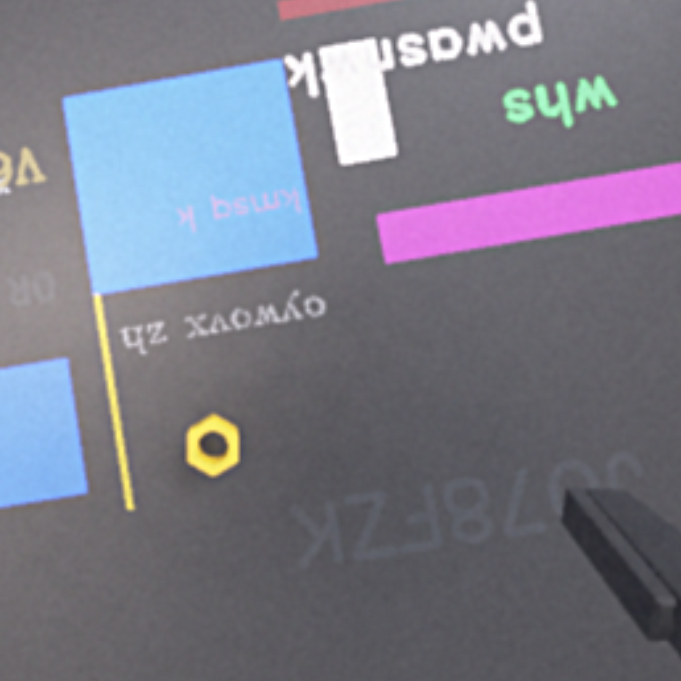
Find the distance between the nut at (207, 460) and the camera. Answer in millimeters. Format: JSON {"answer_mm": 155}
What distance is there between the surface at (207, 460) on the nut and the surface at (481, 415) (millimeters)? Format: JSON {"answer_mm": 56}
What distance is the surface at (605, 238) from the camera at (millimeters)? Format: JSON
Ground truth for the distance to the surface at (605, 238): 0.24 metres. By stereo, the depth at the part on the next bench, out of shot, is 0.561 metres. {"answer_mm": 240}
